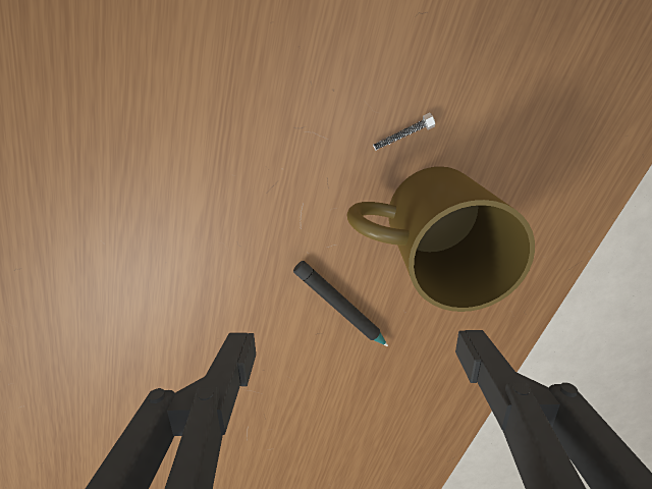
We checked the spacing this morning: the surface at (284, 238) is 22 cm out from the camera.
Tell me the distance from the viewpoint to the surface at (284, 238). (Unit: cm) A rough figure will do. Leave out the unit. 22
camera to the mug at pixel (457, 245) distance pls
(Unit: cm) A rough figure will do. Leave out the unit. 21
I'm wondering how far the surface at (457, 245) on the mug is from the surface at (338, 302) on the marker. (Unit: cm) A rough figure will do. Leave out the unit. 8
